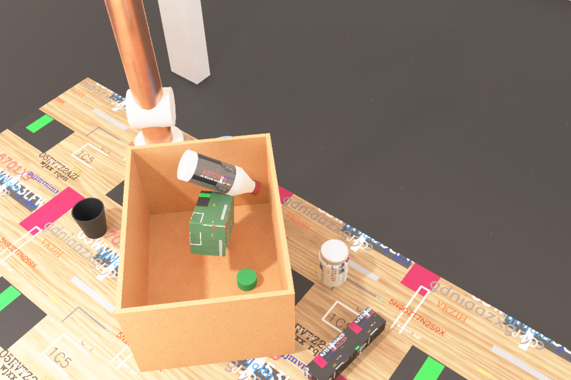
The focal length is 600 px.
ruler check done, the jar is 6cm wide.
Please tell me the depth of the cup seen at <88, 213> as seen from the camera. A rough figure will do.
approx. 137cm

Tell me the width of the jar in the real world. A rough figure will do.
6cm

